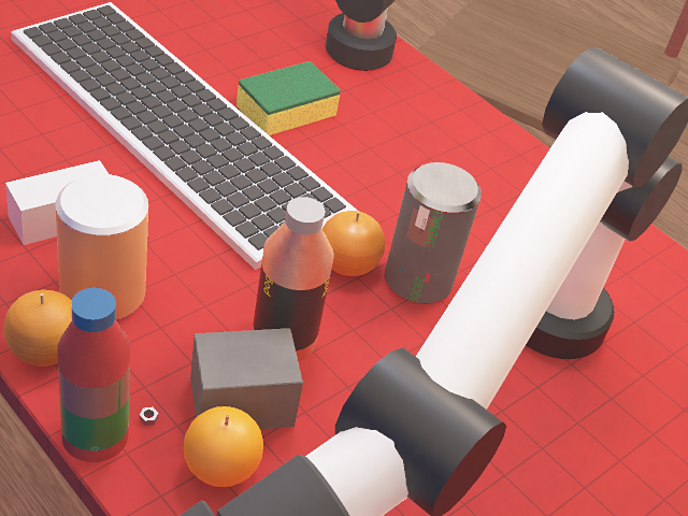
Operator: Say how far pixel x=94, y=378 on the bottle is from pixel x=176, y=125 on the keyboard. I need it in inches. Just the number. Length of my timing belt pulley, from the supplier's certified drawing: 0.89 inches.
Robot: 16.5
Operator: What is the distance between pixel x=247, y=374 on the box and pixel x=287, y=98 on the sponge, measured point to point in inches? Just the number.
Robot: 15.8
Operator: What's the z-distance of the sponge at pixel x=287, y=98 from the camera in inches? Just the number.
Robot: 45
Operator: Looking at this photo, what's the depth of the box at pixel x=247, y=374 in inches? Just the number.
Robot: 32.9
